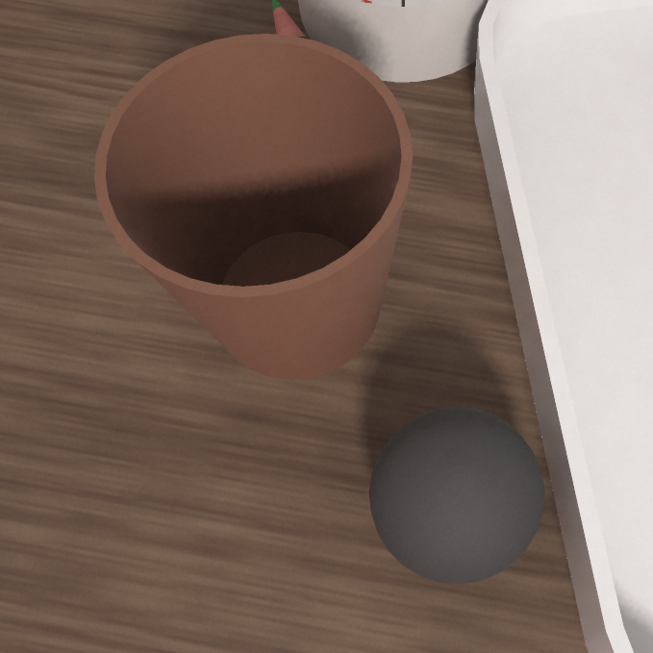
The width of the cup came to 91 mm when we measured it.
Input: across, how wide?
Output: 91 mm.
